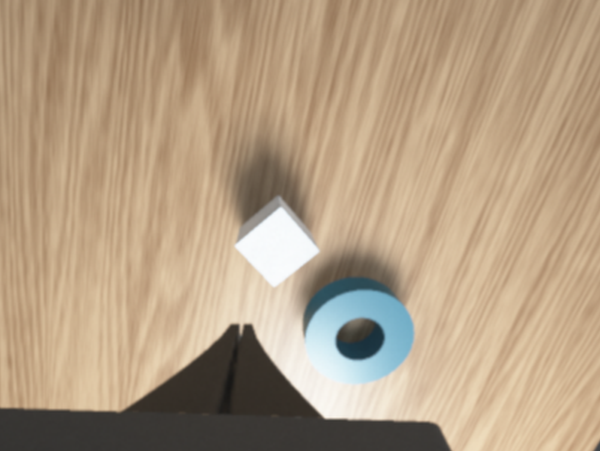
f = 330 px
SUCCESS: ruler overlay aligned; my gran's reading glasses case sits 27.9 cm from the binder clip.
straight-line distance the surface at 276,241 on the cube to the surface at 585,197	19.7 cm
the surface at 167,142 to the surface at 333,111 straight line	9.6 cm
